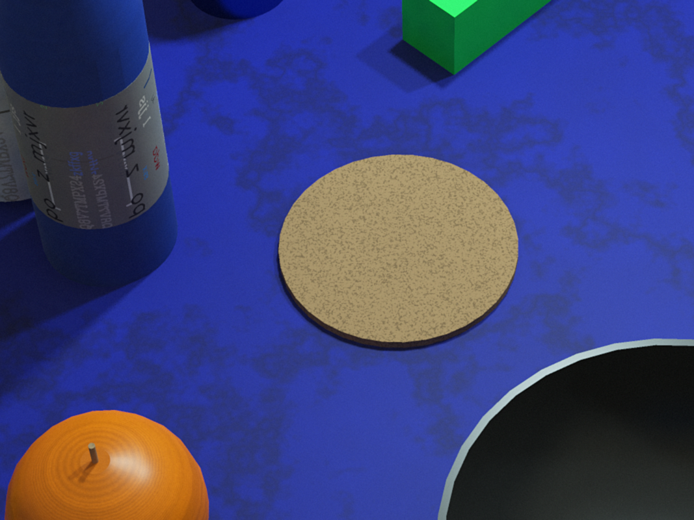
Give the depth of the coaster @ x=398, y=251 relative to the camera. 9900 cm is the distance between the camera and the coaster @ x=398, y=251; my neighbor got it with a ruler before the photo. 9900 cm can't be right. It looks like about 89.3 cm.
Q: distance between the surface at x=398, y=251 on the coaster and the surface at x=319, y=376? 7.1 cm
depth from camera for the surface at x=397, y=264 88.9 cm
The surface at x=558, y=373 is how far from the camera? 78.8 cm
